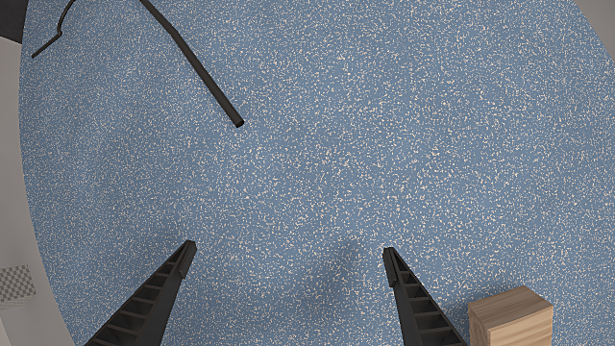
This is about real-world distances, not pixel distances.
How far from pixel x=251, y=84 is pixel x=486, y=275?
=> 19.7 centimetres
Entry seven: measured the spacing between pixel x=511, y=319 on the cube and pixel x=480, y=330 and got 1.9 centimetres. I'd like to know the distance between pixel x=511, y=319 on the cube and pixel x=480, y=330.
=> 1.9 centimetres
